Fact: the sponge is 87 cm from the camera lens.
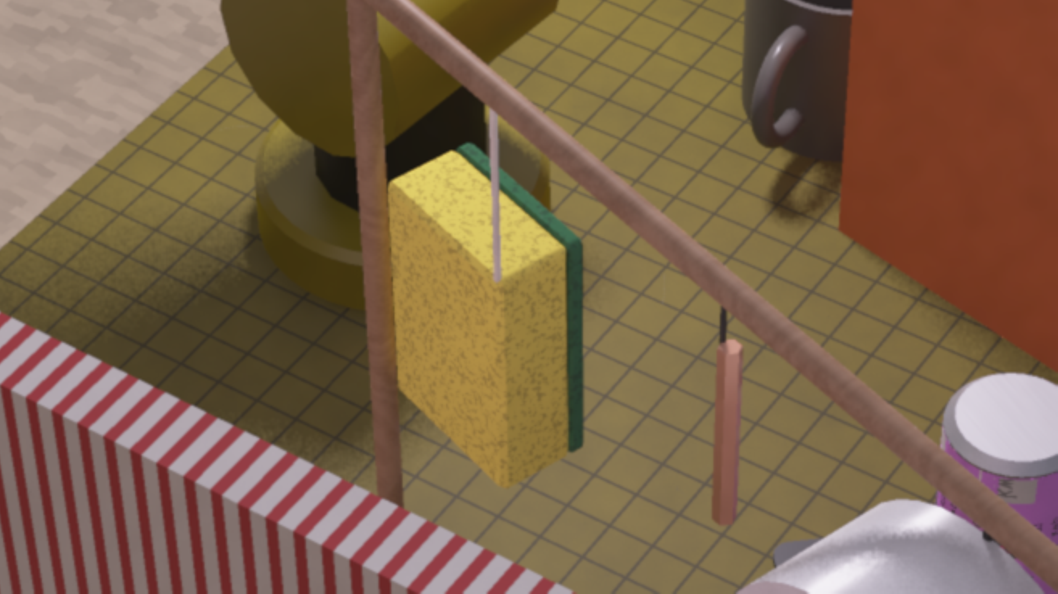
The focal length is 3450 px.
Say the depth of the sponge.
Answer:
87 cm.
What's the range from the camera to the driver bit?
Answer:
78.6 cm.
